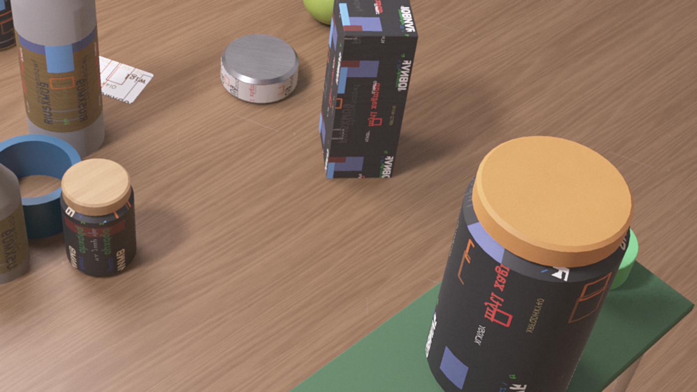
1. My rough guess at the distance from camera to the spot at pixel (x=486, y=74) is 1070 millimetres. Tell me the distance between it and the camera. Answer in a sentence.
Its depth is about 1319 millimetres.
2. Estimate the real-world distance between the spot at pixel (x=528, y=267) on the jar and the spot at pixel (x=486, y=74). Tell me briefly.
roughly 808 millimetres
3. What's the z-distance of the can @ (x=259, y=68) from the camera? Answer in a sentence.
It's 1230 millimetres away.
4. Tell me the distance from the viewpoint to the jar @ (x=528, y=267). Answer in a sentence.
Its depth is about 533 millimetres.
